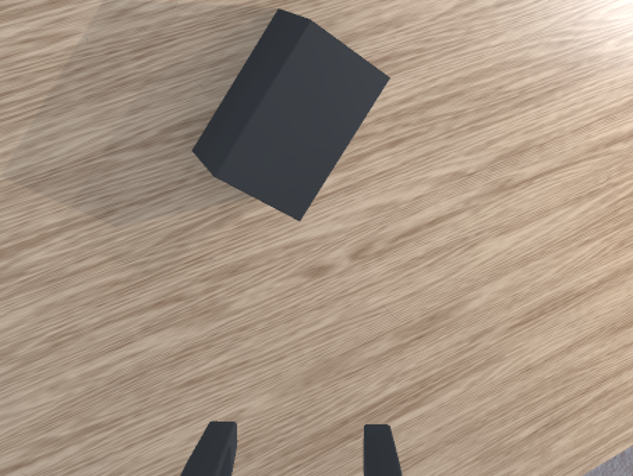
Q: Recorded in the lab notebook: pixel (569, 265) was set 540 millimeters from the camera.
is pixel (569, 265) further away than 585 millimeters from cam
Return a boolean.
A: False
